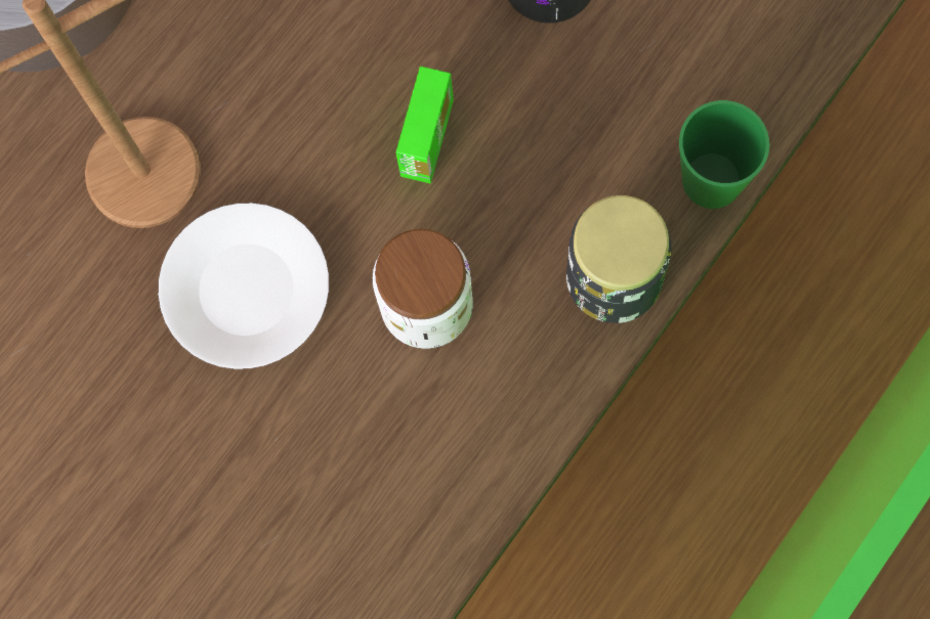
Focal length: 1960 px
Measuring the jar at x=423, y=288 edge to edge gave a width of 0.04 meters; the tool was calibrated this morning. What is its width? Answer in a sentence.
The width across the jar at x=423, y=288 works out to 0.04 meters.
